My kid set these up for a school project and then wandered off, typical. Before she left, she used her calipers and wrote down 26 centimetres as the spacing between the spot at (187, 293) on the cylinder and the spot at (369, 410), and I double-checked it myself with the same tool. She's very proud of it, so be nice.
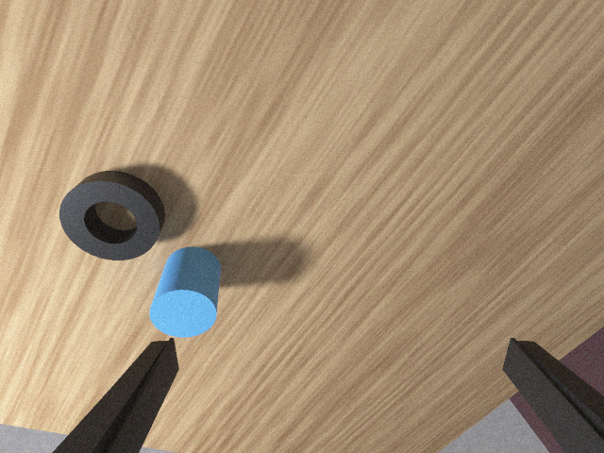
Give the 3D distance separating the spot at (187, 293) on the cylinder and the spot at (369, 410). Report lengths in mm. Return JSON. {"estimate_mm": 260}
